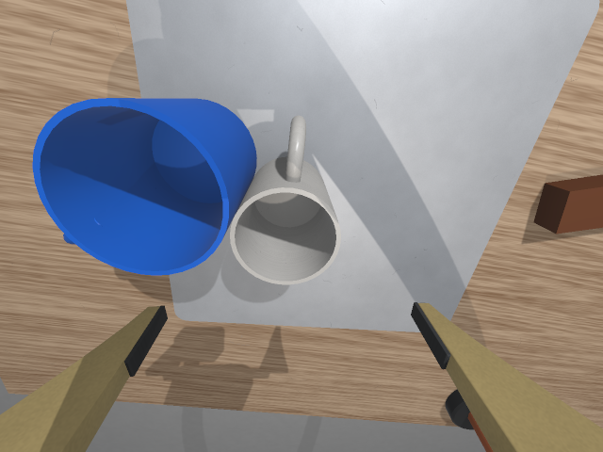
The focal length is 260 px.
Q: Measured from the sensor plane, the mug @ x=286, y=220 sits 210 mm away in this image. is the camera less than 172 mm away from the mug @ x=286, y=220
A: No
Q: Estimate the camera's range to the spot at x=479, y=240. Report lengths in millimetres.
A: 227 mm
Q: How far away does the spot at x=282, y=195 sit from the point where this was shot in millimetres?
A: 200 mm
